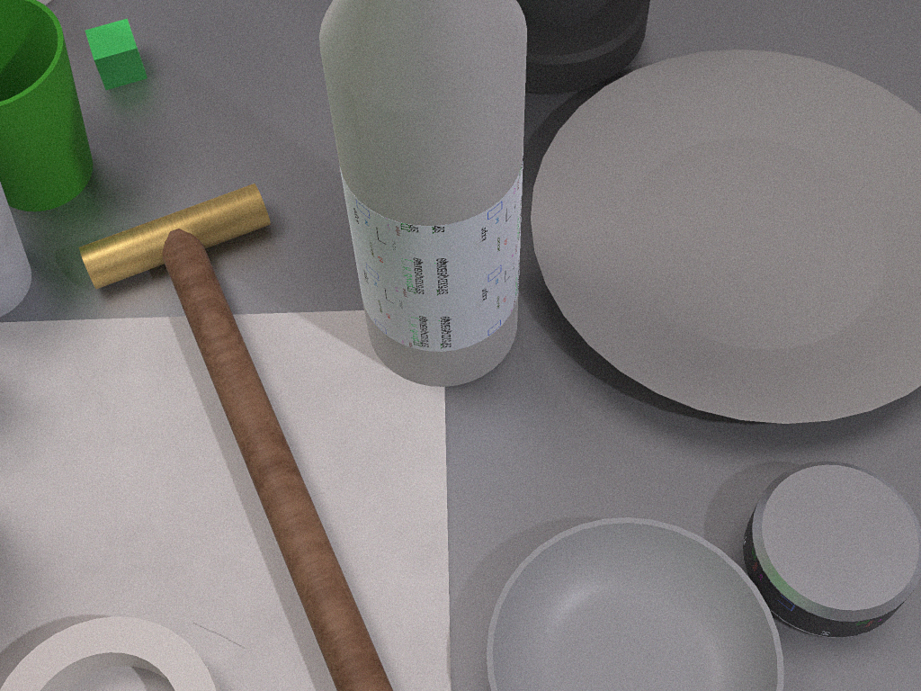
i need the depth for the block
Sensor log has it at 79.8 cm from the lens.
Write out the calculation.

Distance: about 79.8 cm, as given
No estimate is needed, so the answer is 79.8 cm.
